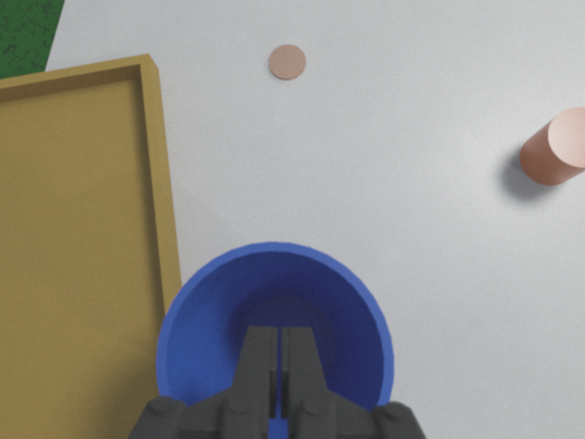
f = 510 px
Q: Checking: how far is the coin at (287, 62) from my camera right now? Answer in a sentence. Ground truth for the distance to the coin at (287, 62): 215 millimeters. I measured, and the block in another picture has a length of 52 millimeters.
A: The distance from the camera to the coin at (287, 62) is 215 millimeters.
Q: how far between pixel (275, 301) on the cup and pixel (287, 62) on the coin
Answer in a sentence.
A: Measured point to point, pixel (275, 301) on the cup and pixel (287, 62) on the coin are 99 millimeters apart.
